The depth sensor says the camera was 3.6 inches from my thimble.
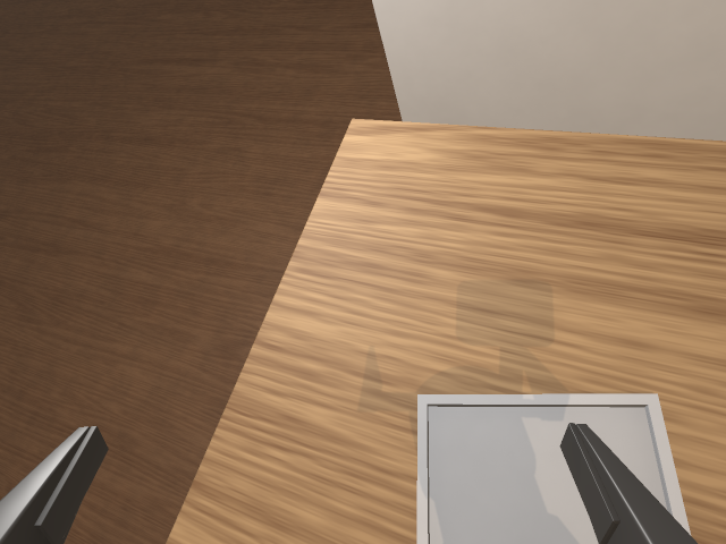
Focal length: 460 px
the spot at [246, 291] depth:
48 inches
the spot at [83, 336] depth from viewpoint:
51 inches
